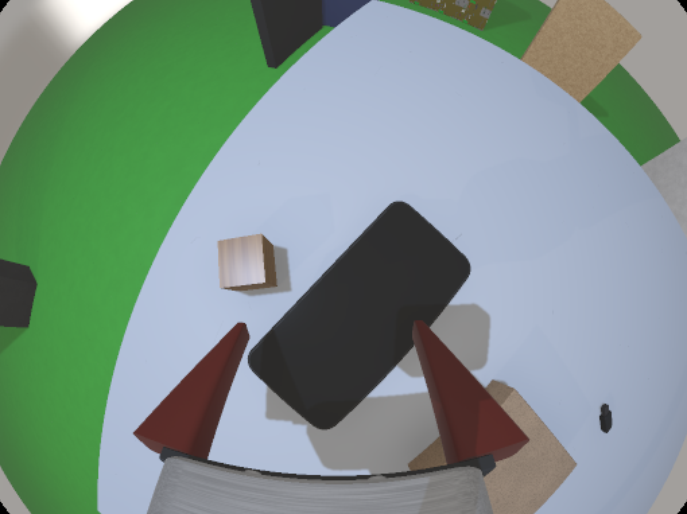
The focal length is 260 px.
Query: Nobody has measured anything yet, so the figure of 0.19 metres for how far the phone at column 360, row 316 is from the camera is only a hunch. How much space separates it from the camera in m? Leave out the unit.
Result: 0.159
